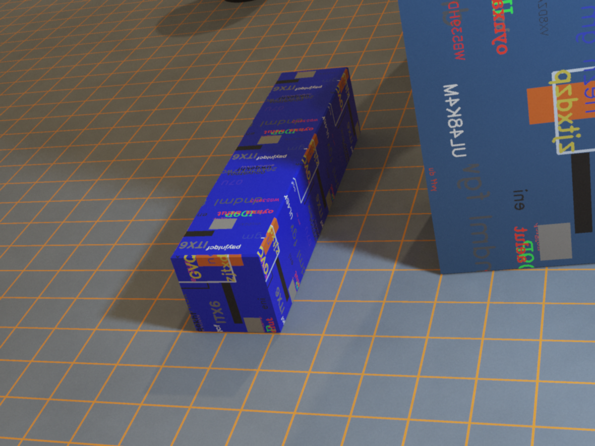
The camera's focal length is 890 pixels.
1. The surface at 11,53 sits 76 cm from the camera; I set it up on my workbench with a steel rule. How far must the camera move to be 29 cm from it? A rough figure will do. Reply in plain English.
It works out to 47 cm.
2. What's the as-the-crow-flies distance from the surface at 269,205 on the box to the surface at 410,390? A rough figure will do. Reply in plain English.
In the real scene, the surface at 269,205 on the box and the surface at 410,390 are separated by 10 cm, point to point.
